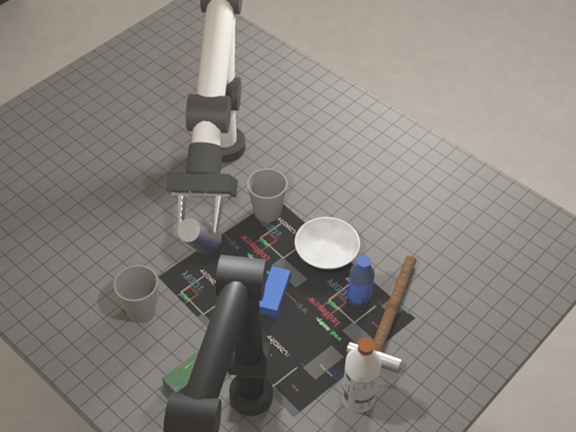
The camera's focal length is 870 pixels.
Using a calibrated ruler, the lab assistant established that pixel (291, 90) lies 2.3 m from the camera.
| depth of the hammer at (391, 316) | 1.82 m |
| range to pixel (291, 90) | 2.3 m |
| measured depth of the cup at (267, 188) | 2.02 m |
